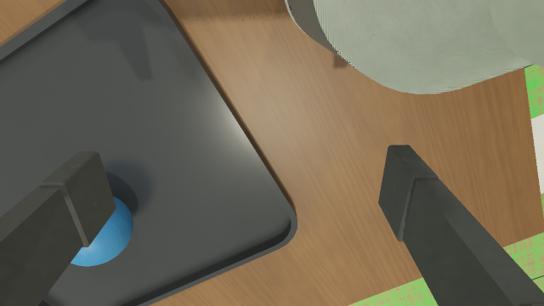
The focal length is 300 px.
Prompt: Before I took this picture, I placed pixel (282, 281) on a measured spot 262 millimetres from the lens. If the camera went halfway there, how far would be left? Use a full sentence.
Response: It works out to 131 millimetres.

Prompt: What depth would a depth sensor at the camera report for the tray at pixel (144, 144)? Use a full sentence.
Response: The range from the camera to the tray at pixel (144, 144) is 194 millimetres.

